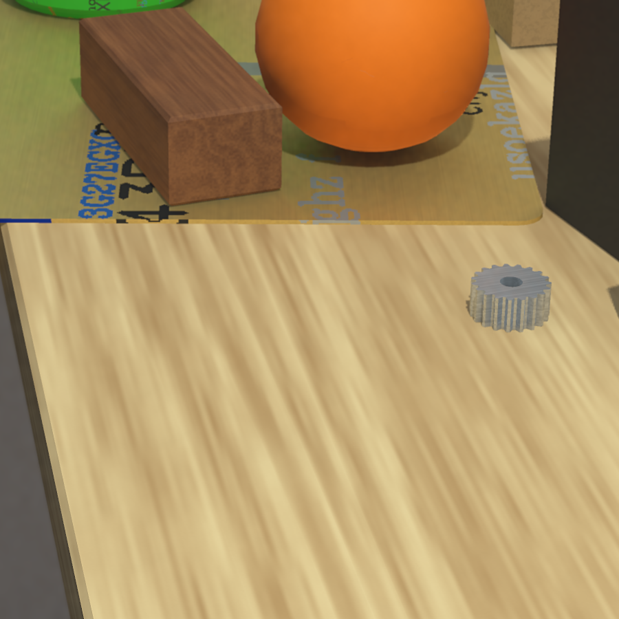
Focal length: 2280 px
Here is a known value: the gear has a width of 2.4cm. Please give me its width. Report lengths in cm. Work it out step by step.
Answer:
Physical size ≈ 2.4 cm (given)
Answer: 2.4 cm
